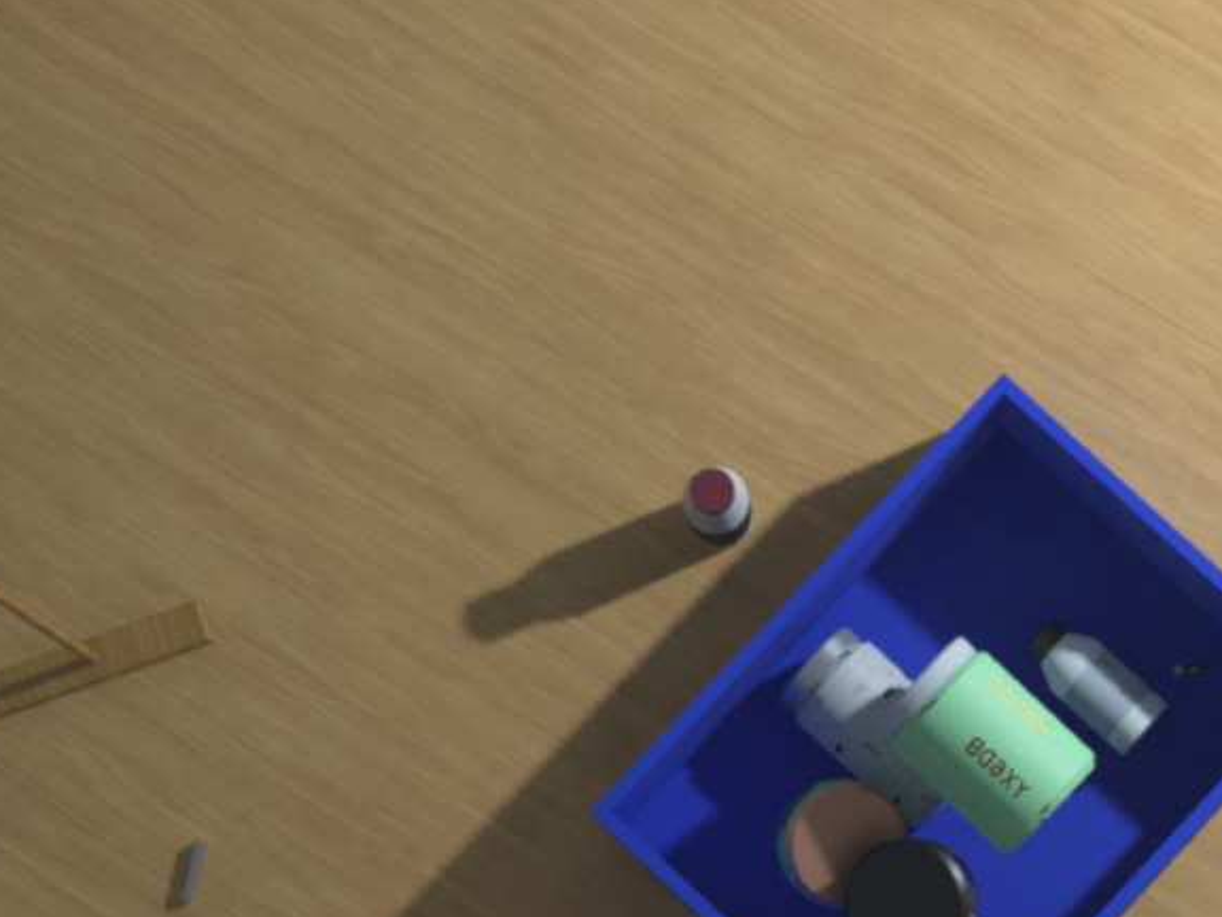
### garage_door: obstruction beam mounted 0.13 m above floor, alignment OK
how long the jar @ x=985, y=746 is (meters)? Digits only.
0.12

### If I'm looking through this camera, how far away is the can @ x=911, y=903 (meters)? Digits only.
2.75

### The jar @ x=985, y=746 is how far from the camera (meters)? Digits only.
2.73

